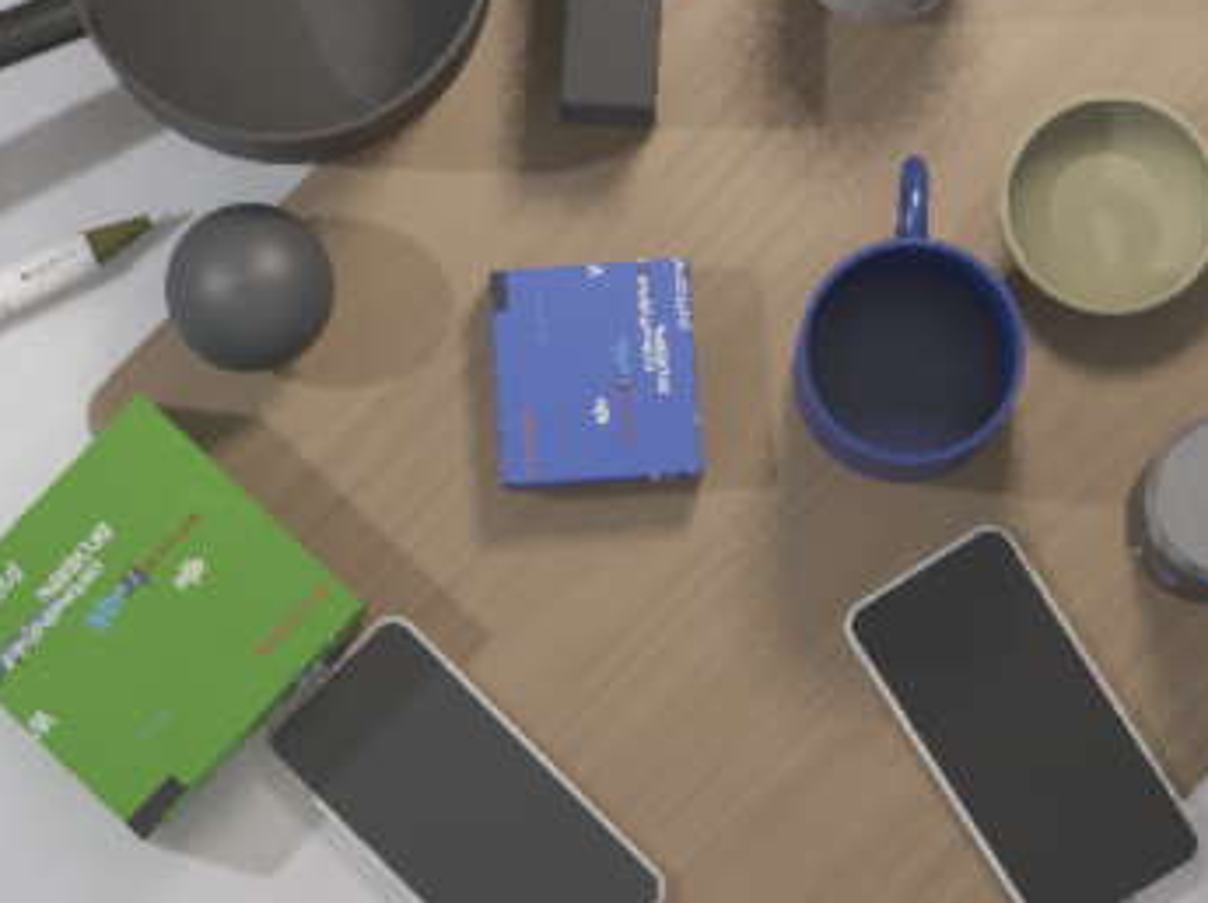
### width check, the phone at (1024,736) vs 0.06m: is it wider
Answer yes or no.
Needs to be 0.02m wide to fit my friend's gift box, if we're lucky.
yes

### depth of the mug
about 3.08m

